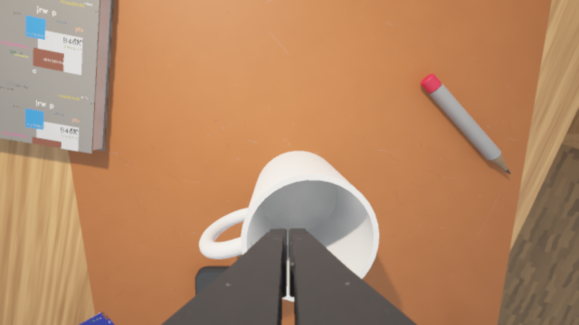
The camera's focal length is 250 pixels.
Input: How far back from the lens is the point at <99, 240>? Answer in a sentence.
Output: The camera depth at the point at <99, 240> is 231 mm.
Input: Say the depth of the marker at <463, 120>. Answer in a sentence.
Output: The camera depth at the marker at <463, 120> is 213 mm.
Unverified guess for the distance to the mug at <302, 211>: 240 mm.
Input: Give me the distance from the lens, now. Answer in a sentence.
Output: The distance from the camera to the mug at <302, 211> is 230 mm.
